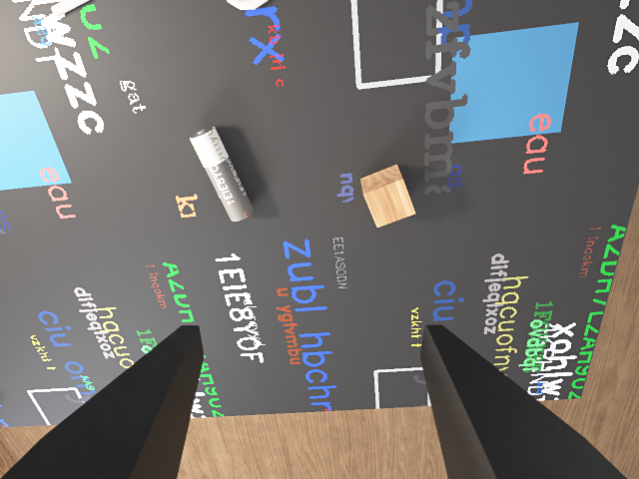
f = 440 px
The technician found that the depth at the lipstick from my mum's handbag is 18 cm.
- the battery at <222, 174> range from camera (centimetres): 29
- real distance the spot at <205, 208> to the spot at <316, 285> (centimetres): 11
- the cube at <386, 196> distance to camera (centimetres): 29
